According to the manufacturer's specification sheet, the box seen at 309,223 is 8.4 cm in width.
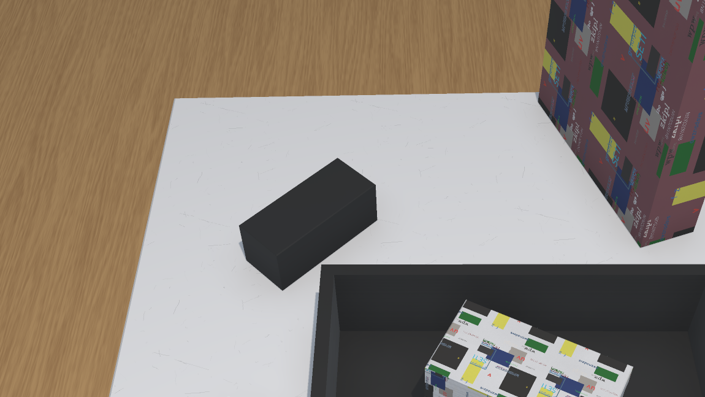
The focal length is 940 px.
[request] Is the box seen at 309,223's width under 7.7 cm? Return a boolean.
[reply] false
